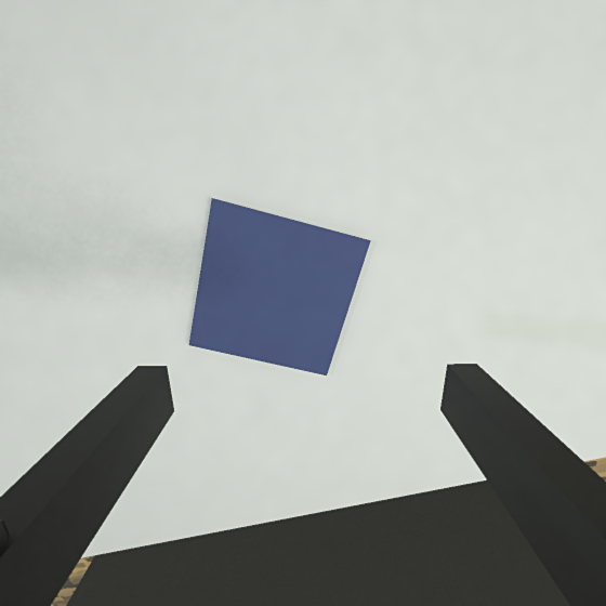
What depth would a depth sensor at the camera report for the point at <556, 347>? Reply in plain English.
I'd say 20.7 cm.
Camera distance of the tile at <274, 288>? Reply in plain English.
Looks like 18.8 cm.
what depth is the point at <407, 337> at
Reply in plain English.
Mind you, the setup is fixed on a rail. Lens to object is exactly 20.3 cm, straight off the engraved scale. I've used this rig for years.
That's 20.3 cm.
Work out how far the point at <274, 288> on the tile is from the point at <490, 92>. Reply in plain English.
It comes to 15.8 cm.
